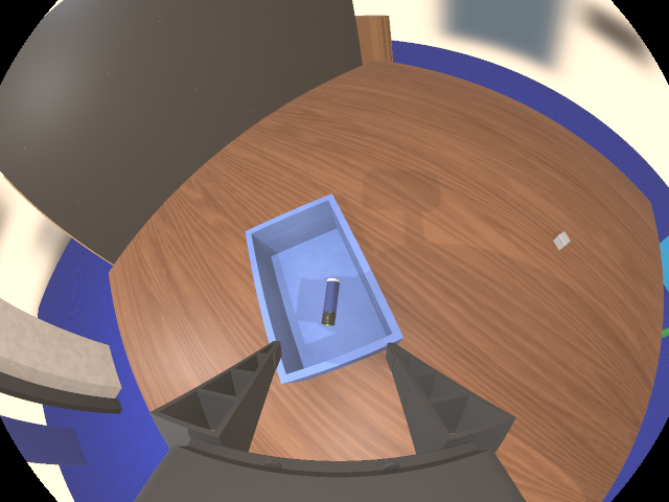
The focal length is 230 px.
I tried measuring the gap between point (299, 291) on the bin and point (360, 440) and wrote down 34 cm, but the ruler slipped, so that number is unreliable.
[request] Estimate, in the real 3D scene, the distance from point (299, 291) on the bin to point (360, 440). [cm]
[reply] 18.2
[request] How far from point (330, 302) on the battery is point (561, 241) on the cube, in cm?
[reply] 32.9
